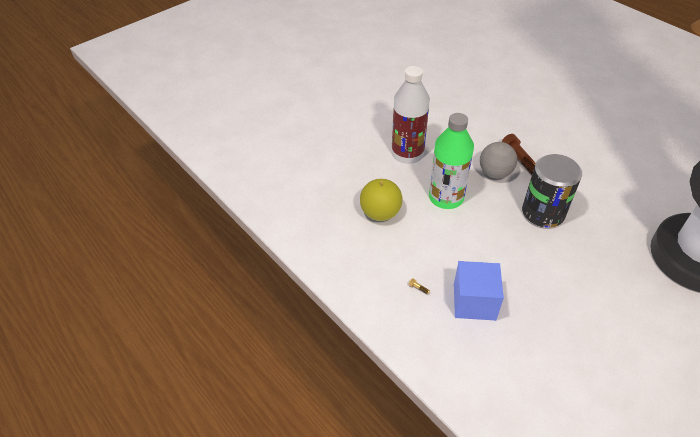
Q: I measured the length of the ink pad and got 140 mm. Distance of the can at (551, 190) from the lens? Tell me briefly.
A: Roughly 923 mm from the viewpoint.
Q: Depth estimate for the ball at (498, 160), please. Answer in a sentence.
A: The camera is 1025 mm from the ball at (498, 160).
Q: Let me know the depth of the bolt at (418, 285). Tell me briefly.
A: Depth: 909 mm.
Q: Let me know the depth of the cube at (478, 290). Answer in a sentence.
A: It's about 838 mm away.
